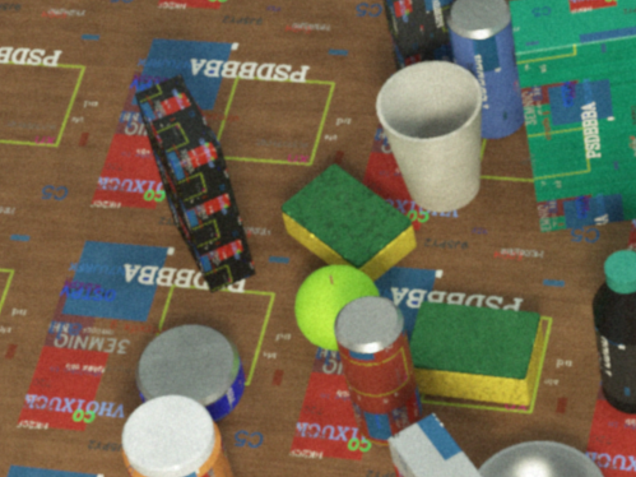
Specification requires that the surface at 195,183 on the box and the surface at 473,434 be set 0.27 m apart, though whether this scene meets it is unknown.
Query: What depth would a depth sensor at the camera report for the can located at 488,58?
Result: 2.32 m.
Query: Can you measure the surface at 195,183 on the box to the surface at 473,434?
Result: 0.29 m.
